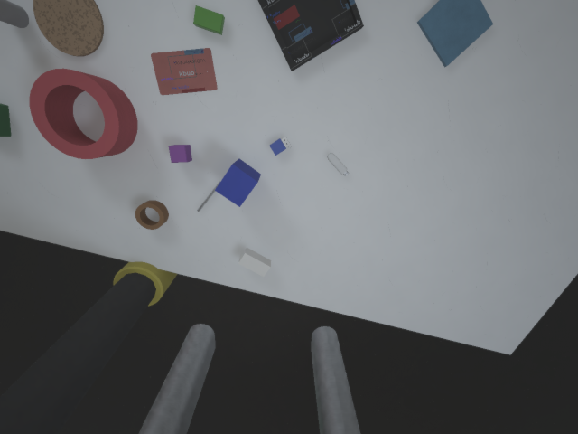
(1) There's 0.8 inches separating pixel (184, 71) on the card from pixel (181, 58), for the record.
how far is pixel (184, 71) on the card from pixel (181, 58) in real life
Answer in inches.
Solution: I'll go with the given 0.8 inches.
